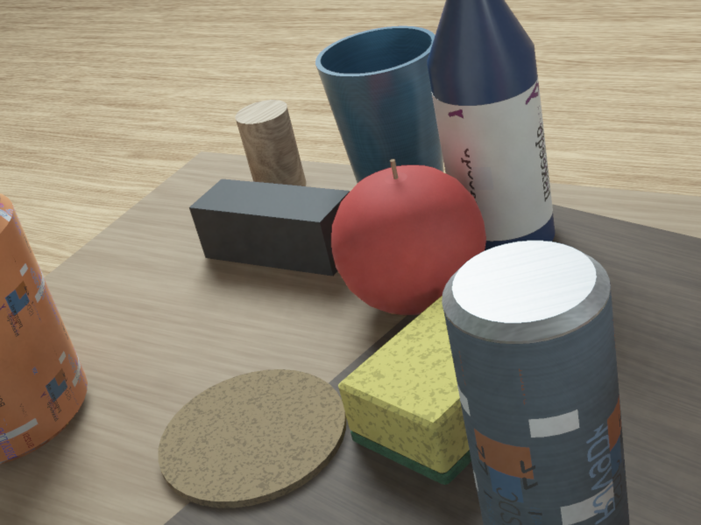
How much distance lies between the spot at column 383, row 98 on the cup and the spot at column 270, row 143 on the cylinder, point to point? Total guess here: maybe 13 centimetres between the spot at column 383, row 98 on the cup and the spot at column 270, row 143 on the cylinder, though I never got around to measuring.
11.6 centimetres

